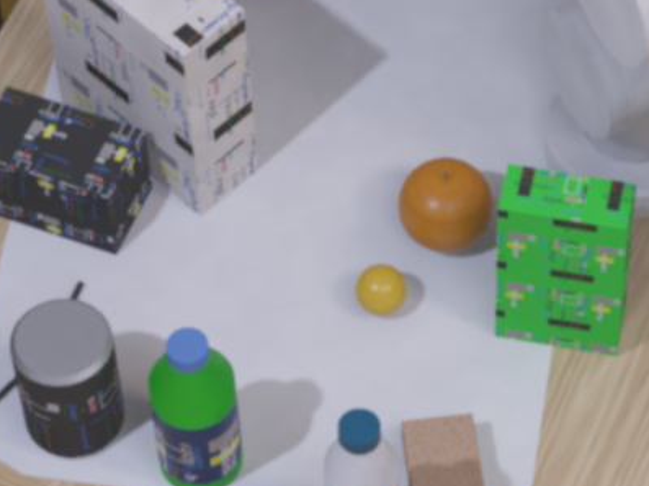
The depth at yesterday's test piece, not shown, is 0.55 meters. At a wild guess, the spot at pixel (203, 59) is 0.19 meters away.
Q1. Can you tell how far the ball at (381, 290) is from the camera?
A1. 2.41 meters

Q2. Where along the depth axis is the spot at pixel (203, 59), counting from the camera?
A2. 2.35 meters

